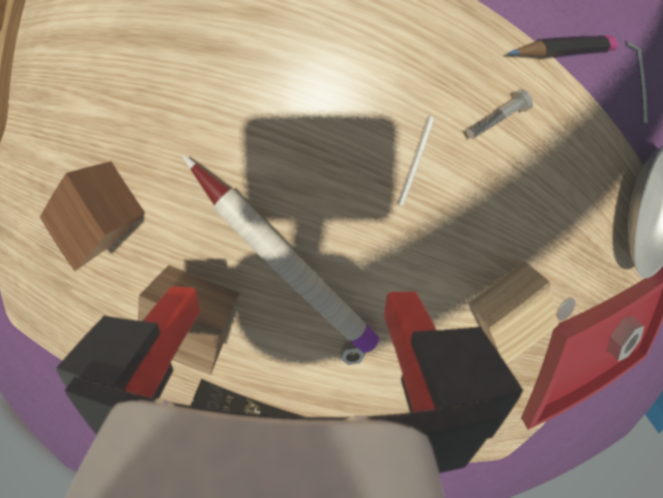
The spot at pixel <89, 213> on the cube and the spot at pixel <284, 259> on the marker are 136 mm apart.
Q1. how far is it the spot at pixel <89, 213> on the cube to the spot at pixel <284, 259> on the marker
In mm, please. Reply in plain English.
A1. Based on your figure, 136 mm.

